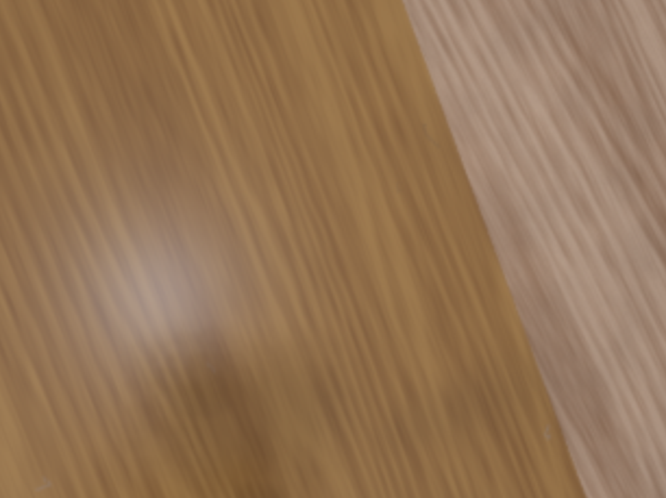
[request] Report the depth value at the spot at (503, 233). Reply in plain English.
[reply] The spot at (503, 233) sits 7.1 inches from the camera.
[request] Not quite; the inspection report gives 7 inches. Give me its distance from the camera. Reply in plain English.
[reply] The range from the camera to the spot at (503, 233) is 7 inches.
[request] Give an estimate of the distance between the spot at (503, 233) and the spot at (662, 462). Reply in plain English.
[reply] Going straight from the spot at (503, 233) to the spot at (662, 462) covers 3.8 inches.
